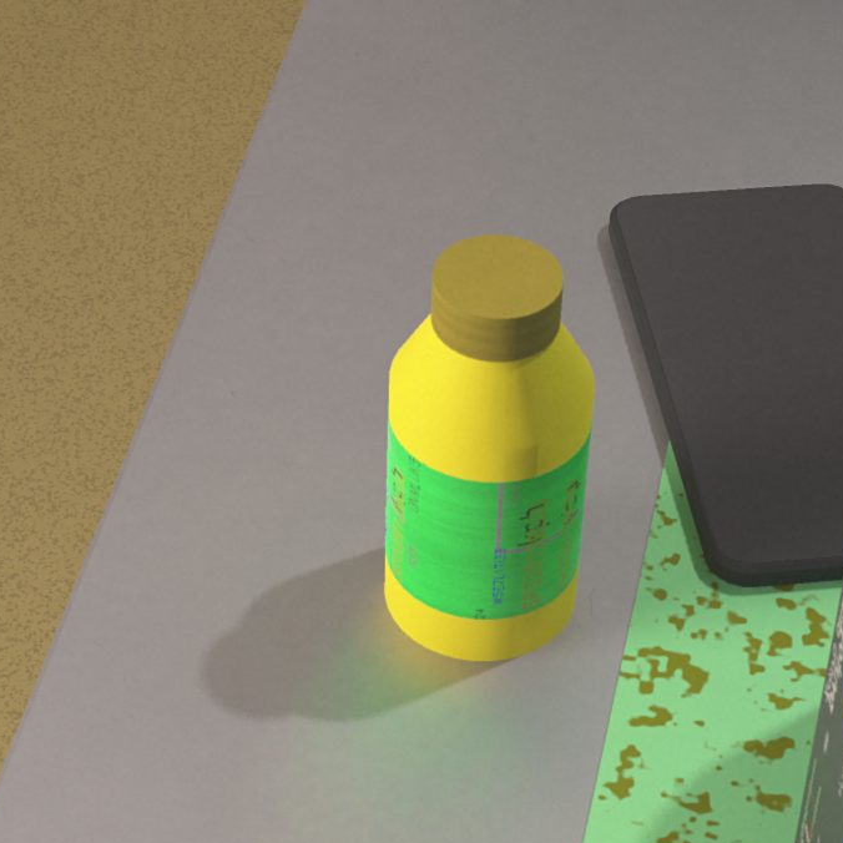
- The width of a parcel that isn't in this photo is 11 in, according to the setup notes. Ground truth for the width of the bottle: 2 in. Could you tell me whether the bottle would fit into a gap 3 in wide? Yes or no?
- Yes
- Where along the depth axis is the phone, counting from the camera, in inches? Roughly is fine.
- Depth: 32 in.
